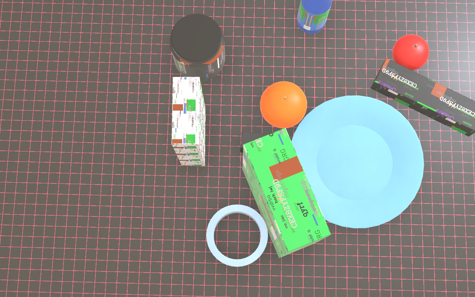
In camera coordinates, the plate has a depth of 1.119 meters.
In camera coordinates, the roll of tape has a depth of 1.083 meters.
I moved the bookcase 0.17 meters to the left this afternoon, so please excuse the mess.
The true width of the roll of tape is 0.098 meters.
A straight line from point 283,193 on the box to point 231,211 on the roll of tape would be 0.193 meters long.
